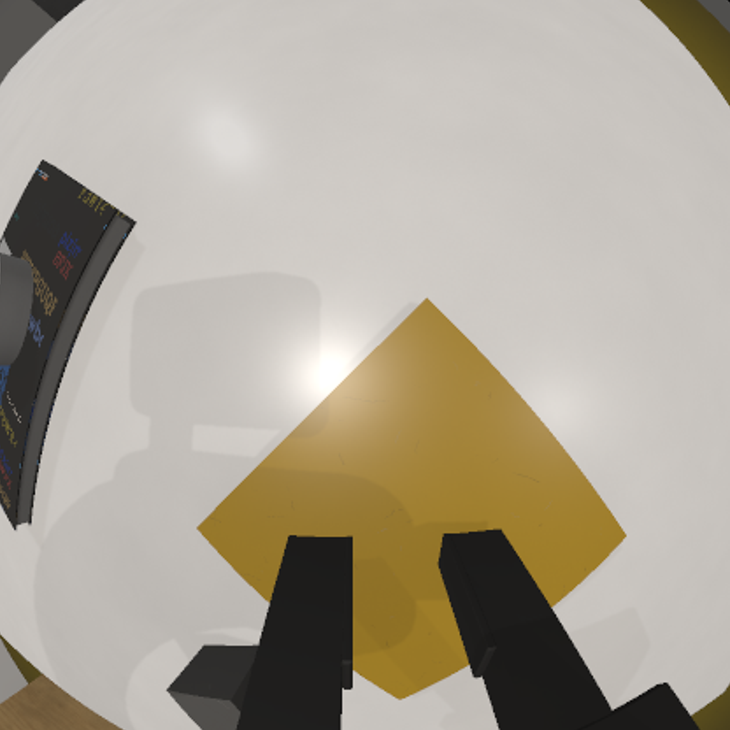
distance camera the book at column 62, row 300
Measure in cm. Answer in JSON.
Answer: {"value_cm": 8.7}
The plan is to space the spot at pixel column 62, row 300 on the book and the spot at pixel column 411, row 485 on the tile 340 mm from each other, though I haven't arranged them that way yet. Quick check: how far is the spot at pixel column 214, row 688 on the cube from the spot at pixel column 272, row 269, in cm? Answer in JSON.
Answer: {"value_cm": 13.1}
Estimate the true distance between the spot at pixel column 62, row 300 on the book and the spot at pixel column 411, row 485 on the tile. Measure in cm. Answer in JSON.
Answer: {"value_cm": 13.5}
